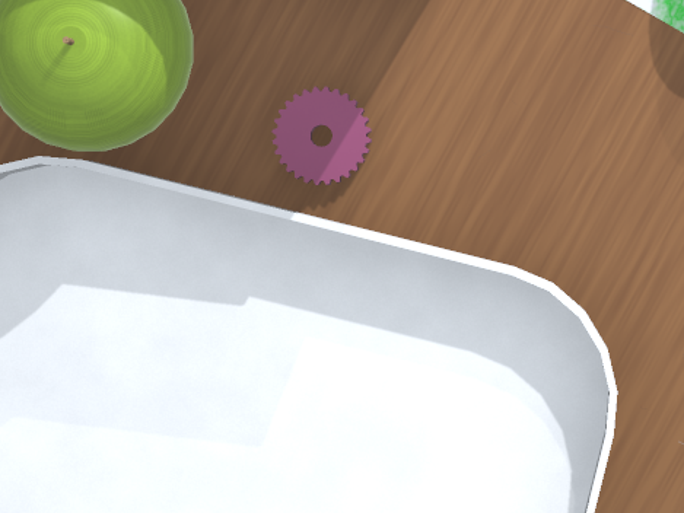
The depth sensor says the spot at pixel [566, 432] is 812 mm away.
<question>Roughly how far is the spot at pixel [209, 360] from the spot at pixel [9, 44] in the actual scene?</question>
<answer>about 118 mm</answer>
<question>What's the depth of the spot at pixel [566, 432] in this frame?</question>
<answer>812 mm</answer>
